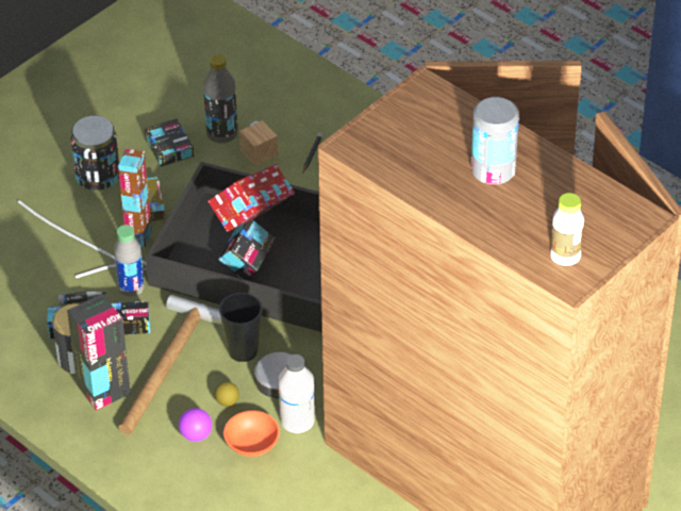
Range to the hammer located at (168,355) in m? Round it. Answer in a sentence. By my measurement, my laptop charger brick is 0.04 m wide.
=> The depth is 4.4 m.
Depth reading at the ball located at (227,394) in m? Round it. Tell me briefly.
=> Somewhere near 4.3 m.
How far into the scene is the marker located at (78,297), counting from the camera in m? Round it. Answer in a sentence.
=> It's about 4.5 m away.
